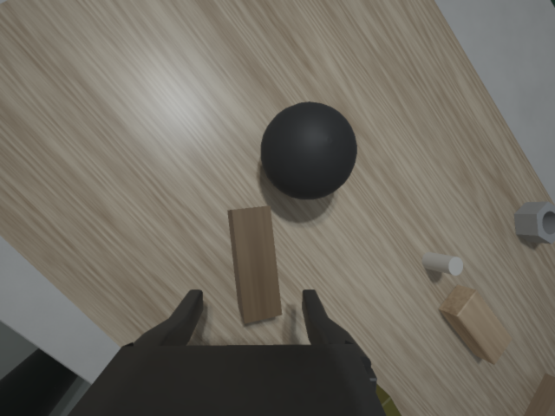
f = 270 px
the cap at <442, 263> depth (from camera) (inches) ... 9.1
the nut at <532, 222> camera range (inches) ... 10.8
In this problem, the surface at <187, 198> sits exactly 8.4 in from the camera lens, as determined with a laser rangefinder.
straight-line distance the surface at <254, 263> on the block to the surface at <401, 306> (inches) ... 6.8
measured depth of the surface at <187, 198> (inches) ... 8.4
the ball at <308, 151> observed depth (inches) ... 6.6
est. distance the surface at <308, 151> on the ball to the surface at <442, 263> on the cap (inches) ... 7.3
